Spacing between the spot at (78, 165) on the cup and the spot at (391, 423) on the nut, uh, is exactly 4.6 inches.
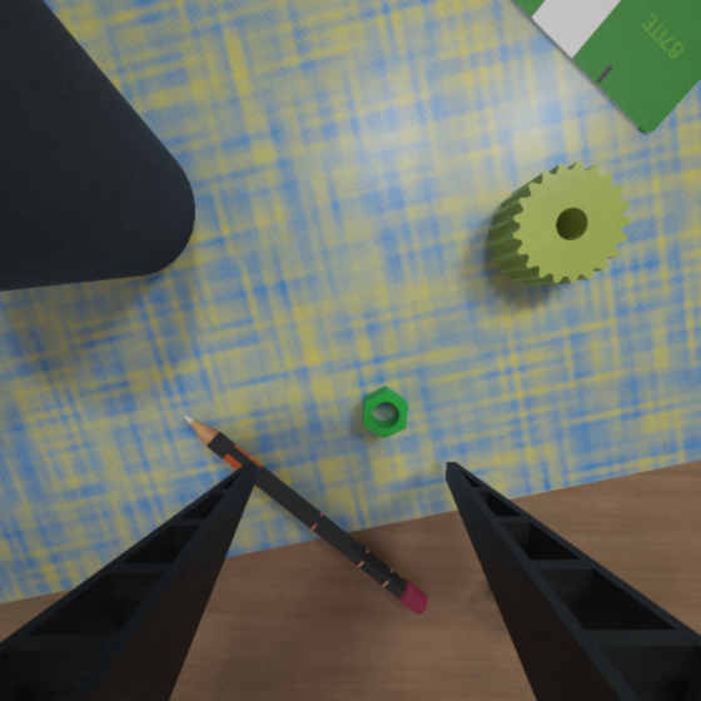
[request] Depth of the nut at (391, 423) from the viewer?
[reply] 5.3 inches
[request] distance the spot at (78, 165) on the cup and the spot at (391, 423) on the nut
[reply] 4.6 inches
